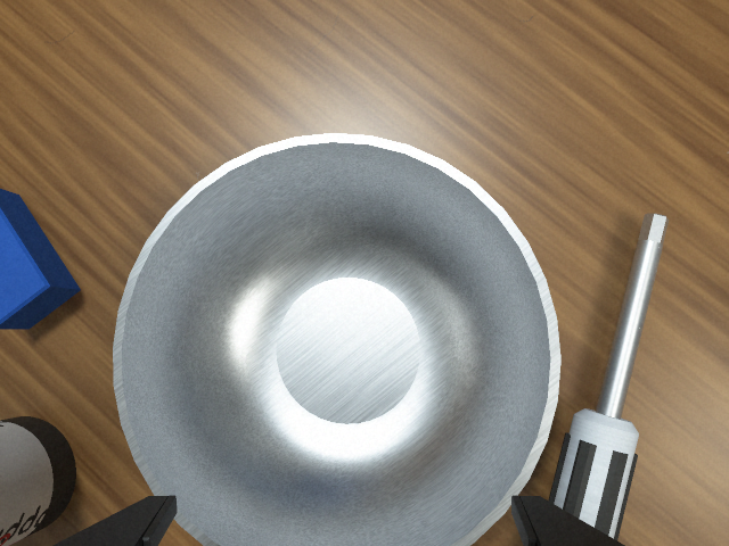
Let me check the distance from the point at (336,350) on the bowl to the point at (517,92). roughly 122 millimetres
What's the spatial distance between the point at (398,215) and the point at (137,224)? roughly 109 millimetres
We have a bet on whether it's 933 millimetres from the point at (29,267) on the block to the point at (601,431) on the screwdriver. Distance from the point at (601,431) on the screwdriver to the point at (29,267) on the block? roughly 213 millimetres
